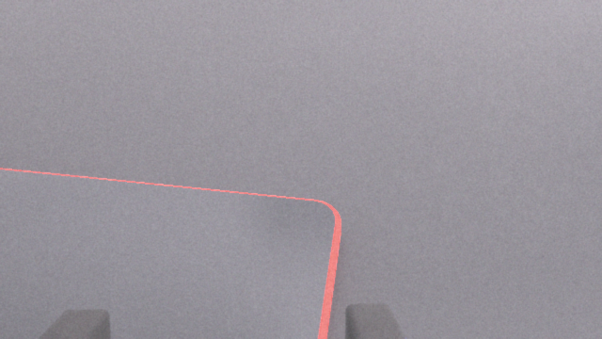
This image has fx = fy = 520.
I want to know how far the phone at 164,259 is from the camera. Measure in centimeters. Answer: 17 centimeters
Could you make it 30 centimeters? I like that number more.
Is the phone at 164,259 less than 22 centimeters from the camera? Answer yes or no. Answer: yes
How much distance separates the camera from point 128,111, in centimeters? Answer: 24 centimeters
